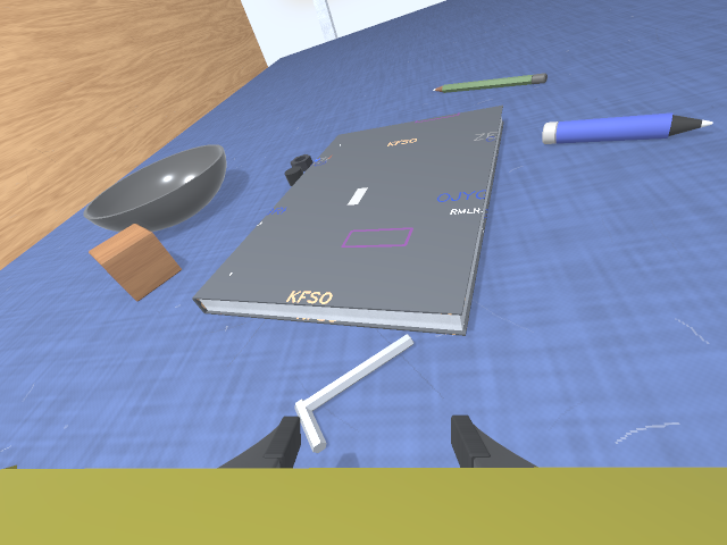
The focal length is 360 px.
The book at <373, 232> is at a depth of 0.215 m.
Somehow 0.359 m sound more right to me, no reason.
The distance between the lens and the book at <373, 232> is 0.215 m.
